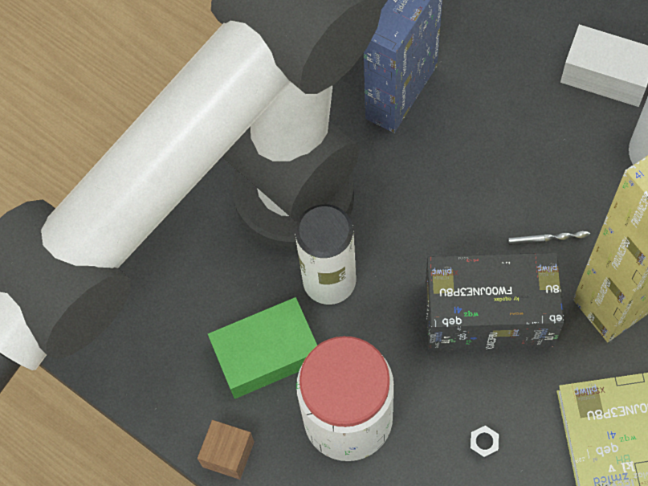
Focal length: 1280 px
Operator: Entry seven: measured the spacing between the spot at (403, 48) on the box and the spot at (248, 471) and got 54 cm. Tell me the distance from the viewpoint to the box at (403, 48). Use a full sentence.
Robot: The distance from the camera to the box at (403, 48) is 153 cm.
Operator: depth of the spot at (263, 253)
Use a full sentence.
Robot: Seen from the camera, the spot at (263, 253) lies at a depth of 164.3 cm.
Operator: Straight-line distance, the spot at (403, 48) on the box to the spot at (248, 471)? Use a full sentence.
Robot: Measured point to point, the spot at (403, 48) on the box and the spot at (248, 471) are 54 cm apart.
